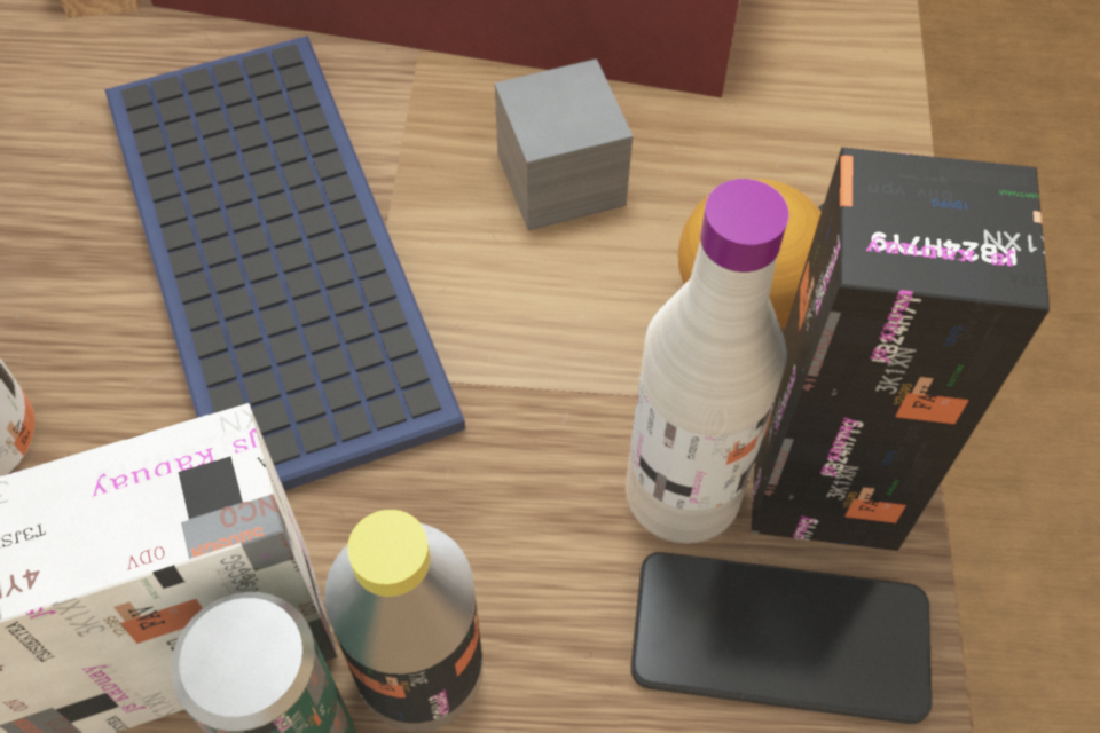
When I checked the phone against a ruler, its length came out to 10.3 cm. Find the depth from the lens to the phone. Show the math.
Physical size ≈ 10.3 cm (from the question)
Opposite edges: (636, 618), (929, 656)
Apparent size = √((929 - 636)² + (656 - 618)²) = 295 px
Focal length ≈ 1250 px
Distance = focal length · physical size / apparent size = 1250 · 10.3 / 295 = 43.6 cm
